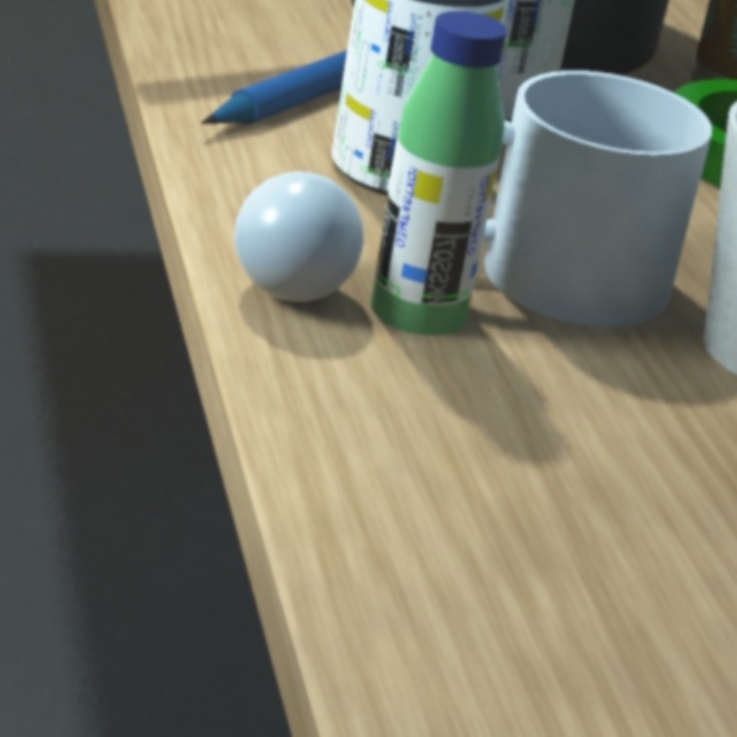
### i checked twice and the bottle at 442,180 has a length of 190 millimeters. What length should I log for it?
190 millimeters

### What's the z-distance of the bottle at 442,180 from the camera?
1079 millimeters

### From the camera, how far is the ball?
1091 millimeters

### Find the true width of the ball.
74 millimeters

